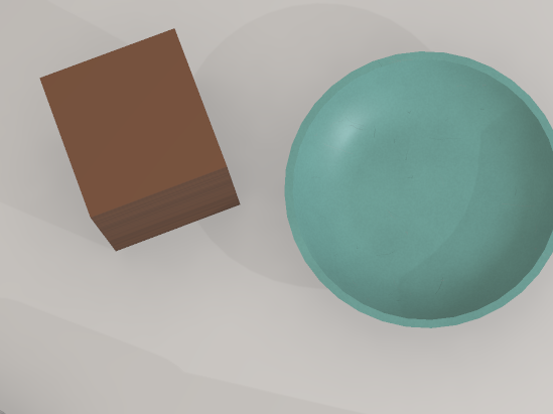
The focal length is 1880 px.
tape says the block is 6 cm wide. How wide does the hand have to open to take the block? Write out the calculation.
Physical span: about 6.0 cm, as given
Answer: 6.0 cm
